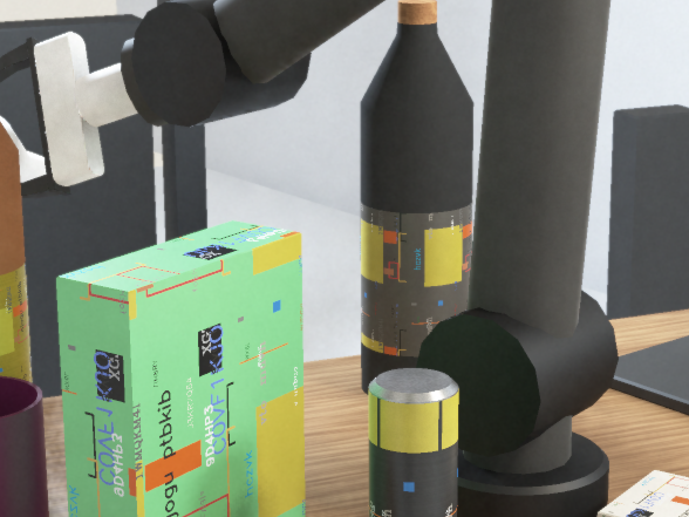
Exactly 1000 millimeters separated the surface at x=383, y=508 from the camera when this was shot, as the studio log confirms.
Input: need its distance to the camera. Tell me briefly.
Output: The camera is 1000 millimeters from the surface at x=383, y=508.
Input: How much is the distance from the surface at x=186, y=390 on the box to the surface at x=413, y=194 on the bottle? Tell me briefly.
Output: 357 millimeters
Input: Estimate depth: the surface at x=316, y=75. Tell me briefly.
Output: Depth: 5000 millimeters.
